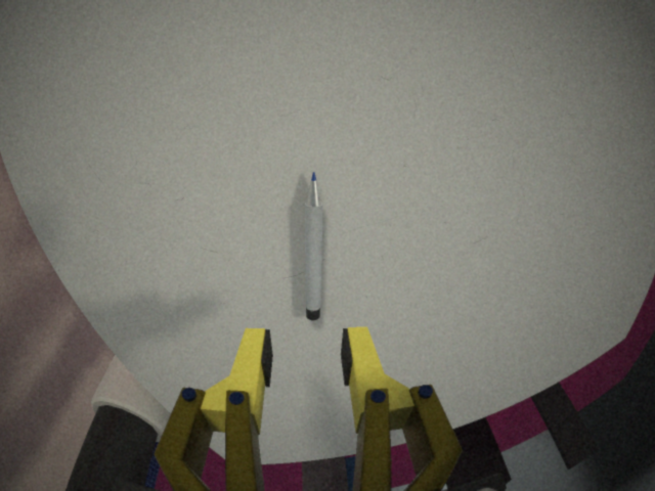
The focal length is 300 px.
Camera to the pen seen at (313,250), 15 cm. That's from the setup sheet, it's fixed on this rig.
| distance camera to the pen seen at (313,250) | 15 cm |
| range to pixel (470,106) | 13 cm |
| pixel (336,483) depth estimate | 140 cm |
